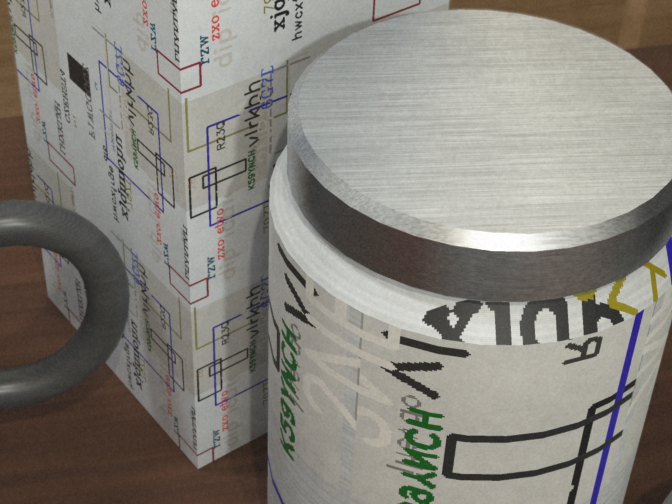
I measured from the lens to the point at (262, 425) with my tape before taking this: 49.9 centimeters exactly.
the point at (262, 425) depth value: 49.9 centimeters
